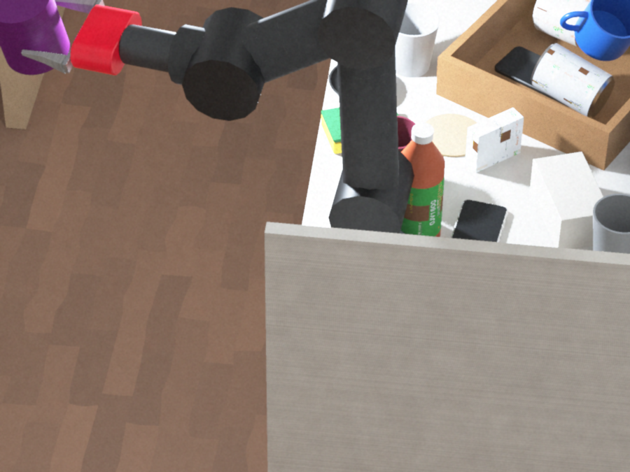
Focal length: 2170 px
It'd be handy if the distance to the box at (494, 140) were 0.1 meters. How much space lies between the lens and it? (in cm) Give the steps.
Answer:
True span ~ 9.3 cm
Endpoints: (466, 152), (522, 127)
Apparent span = sqrt((522 - 466)**2 + (152 - 127)**2) = 61 px
Depth = focal length * true span / apparent span = 2170 * 9.3 / 61 = 330.8 cm
